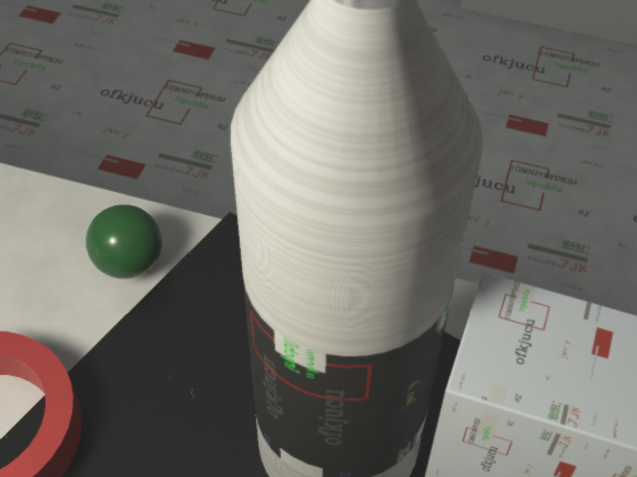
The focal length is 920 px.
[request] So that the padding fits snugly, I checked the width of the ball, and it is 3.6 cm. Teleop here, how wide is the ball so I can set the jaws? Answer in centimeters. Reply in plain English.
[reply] The stated value is 3.6 cm.
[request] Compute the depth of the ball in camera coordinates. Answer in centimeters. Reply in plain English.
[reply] 44.6 cm from the camera.
